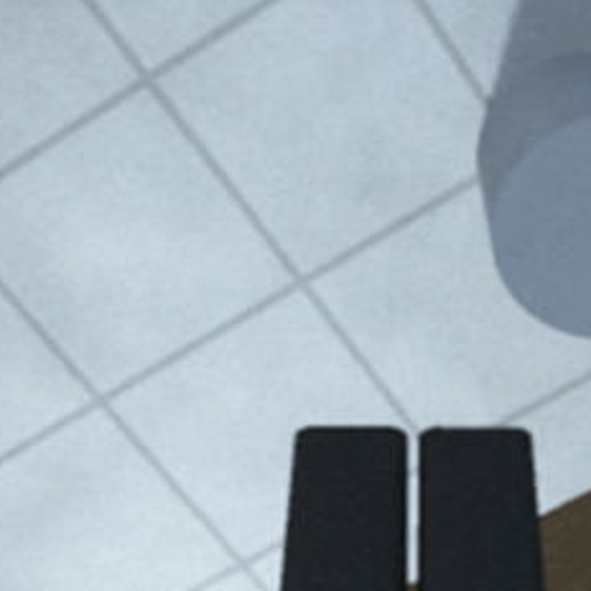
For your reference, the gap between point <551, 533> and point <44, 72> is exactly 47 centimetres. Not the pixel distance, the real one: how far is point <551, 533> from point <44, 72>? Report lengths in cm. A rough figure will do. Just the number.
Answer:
47
